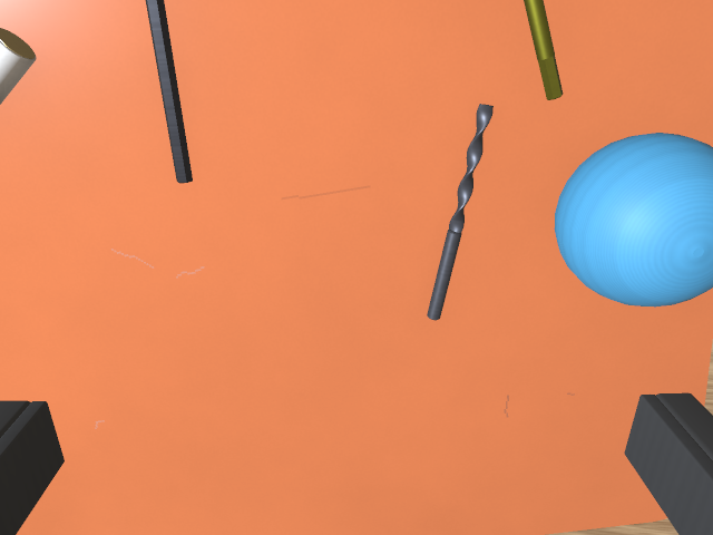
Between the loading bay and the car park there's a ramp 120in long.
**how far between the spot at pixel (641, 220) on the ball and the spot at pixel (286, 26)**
I get 3.8in.

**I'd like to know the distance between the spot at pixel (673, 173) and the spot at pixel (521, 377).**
Straight line: 3.4in.

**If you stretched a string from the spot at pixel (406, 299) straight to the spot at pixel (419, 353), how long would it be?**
The distance is about 0.8in.

